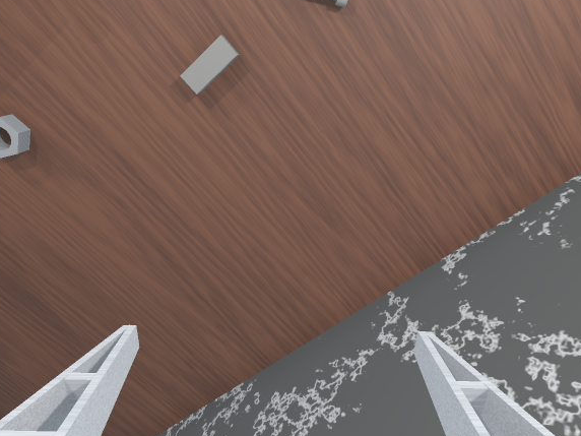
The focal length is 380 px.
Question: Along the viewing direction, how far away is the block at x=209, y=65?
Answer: 35.7 cm

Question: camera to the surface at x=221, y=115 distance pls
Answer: 39.5 cm

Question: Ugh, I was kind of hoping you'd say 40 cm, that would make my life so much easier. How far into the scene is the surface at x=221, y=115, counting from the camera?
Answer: 39.5 cm

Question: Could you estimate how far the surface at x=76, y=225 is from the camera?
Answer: 43.8 cm

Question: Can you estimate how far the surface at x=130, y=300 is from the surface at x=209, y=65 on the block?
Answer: 30.6 cm

